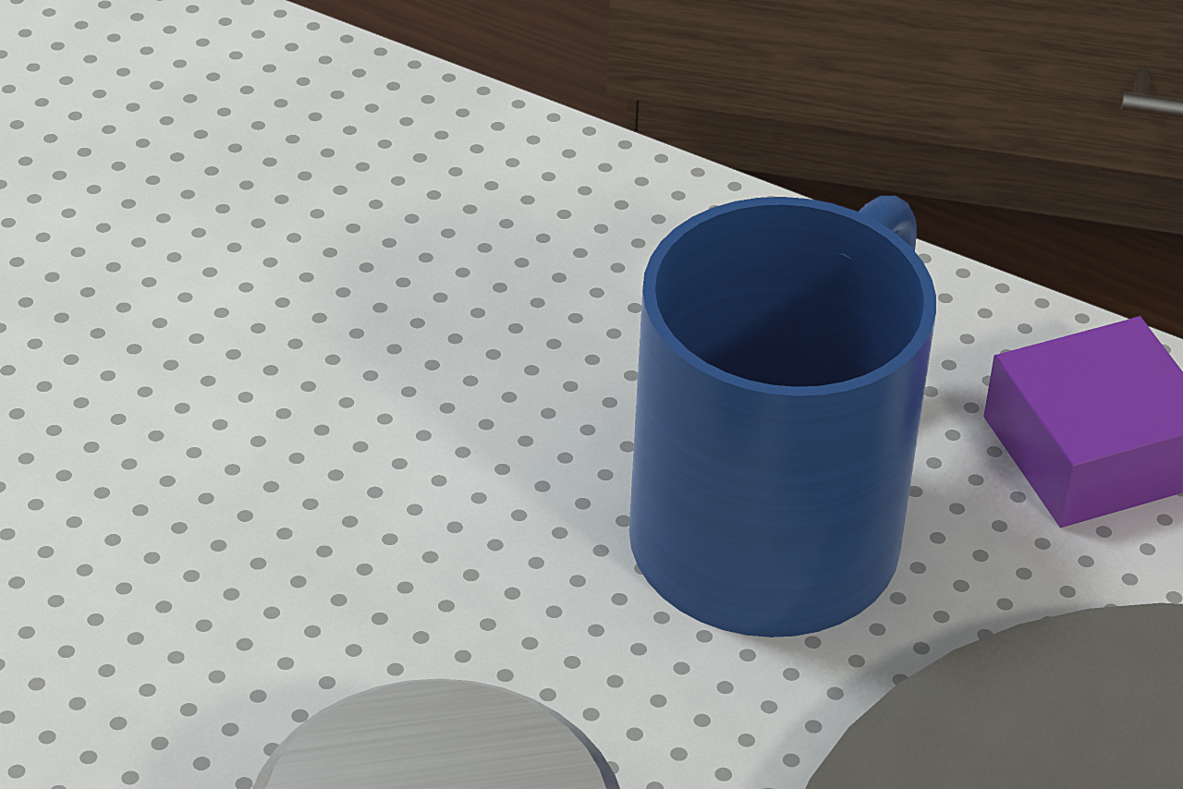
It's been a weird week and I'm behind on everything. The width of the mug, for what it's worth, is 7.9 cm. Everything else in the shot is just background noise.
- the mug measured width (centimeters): 7.9
